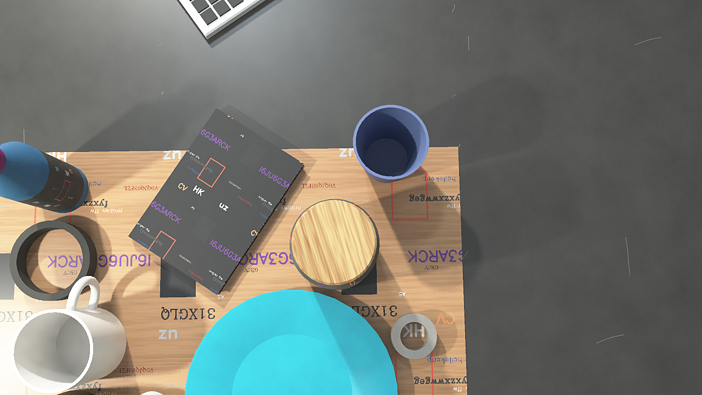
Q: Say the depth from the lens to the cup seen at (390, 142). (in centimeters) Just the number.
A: 83
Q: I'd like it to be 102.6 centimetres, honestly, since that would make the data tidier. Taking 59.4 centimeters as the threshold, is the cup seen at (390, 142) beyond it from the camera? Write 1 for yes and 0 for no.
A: 1
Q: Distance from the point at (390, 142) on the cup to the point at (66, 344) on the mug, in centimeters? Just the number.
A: 44.7
